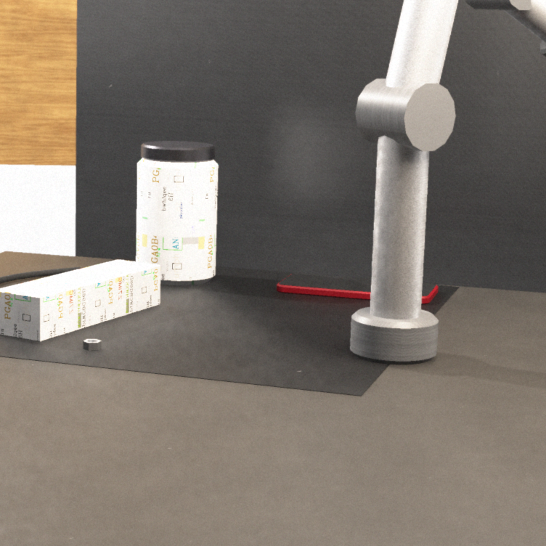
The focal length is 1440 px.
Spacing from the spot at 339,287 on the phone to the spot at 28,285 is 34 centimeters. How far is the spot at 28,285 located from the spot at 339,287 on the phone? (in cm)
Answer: 34
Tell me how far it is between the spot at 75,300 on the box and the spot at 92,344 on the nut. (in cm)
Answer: 7.6
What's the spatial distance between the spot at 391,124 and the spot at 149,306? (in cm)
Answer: 33.1
